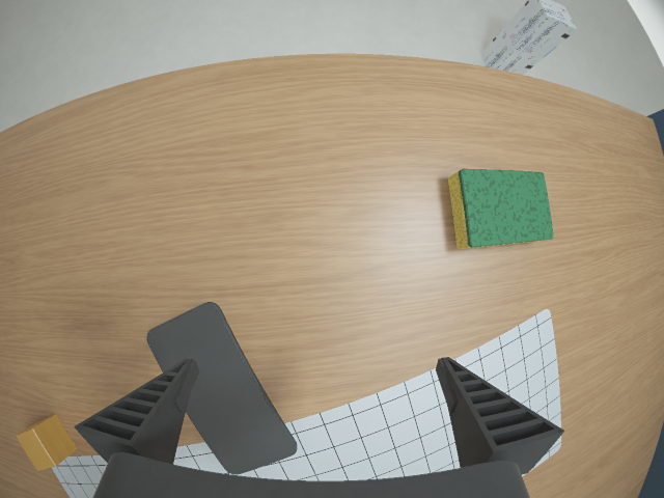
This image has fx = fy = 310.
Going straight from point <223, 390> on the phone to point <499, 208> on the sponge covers 28.8 cm.
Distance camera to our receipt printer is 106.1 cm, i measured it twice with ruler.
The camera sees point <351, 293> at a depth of 26 cm.
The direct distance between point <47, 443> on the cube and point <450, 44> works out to 190.9 cm.
